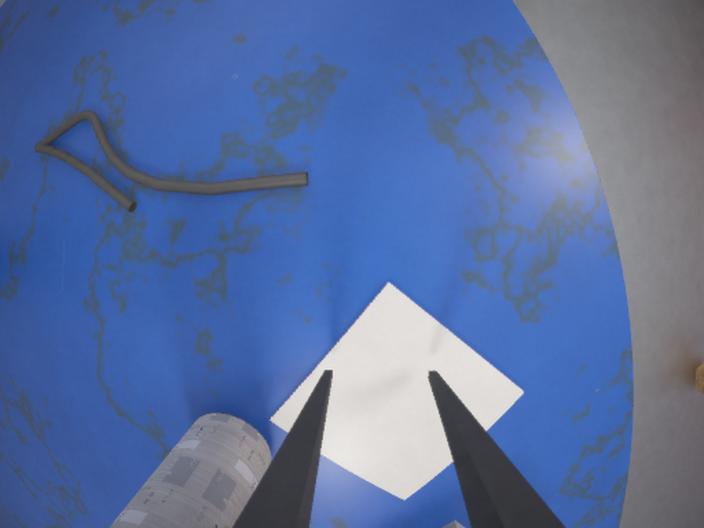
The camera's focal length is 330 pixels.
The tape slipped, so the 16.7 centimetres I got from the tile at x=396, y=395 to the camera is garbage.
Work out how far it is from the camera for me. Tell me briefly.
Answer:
Somewhere near 16.3 centimetres.
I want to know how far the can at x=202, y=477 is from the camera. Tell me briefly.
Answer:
Depth: 11.5 centimetres.
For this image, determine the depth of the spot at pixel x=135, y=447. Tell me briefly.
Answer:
Somewhere near 18.2 centimetres.
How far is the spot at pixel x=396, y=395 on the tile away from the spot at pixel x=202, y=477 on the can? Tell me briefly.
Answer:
My estimate is 10.5 centimetres.
